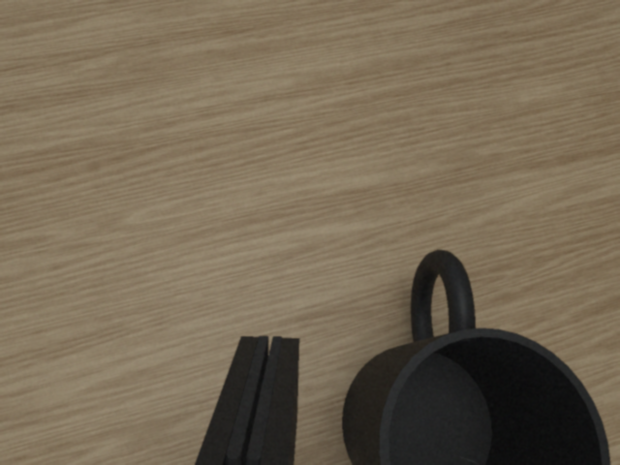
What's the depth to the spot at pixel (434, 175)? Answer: About 27.2 centimeters.
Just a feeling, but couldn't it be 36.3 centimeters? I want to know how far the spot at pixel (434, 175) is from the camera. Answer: About 27.2 centimeters.
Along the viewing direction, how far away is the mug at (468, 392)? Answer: About 23.5 centimeters.
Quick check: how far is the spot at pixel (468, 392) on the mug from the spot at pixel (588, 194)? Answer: About 13.8 centimeters.
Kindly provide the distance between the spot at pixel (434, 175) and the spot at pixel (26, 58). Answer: About 24.5 centimeters.
